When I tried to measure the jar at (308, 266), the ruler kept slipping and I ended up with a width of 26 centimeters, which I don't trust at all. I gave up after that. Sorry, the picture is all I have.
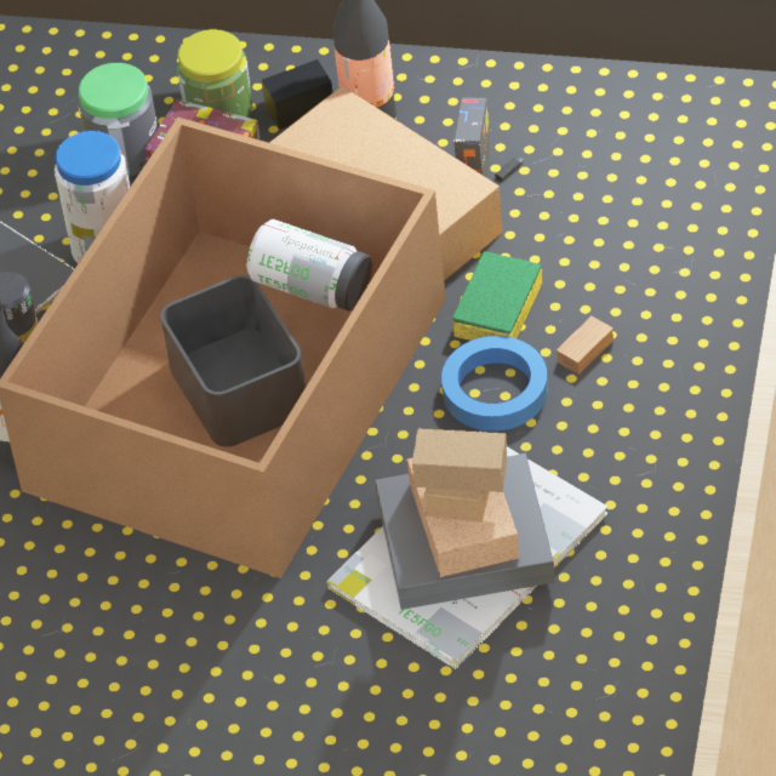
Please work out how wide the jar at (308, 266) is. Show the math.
Depth ≈ 367.7 cm
Opposite edges: (298, 296), (319, 235)
Apparent span = sqrt((319 - 298)^2 + (296 - 235)^2) = 65 px
Focal length ≈ 3560 px
True span = depth * apparent span / focal length = 367.7 * 65 / 3560 = 6.7 cm
